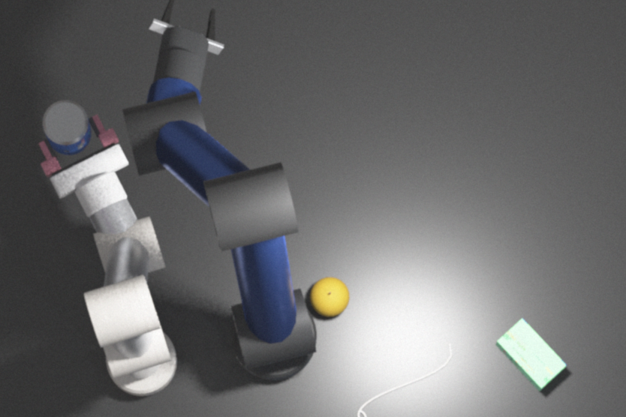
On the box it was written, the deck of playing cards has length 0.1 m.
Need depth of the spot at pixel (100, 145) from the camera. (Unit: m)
About 3.9 m

